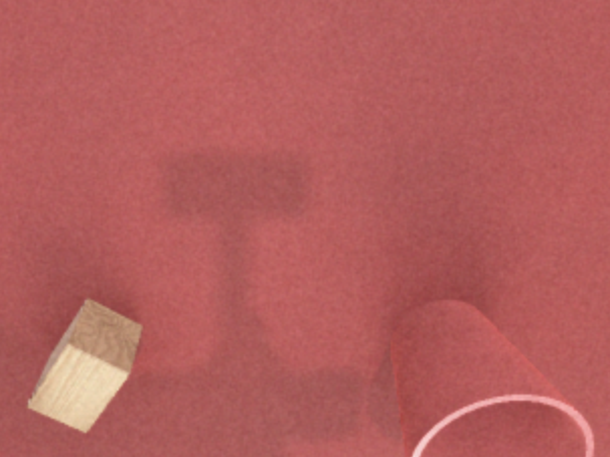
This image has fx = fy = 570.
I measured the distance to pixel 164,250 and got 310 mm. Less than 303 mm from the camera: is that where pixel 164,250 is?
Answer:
No
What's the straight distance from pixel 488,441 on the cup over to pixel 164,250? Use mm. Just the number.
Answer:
208
